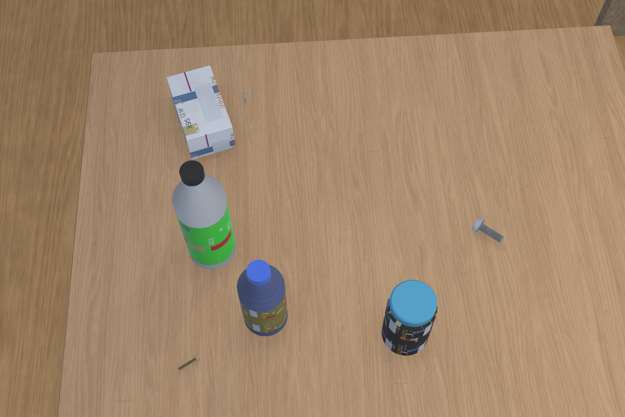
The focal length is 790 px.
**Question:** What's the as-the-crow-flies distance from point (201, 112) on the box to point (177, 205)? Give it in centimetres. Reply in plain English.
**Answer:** About 24.4 cm apart.

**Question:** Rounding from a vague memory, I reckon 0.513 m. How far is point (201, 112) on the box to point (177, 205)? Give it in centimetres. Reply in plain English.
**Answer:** I get 24.4 cm.

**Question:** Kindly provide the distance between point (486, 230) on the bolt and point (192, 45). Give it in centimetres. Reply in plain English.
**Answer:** Around 158 cm.

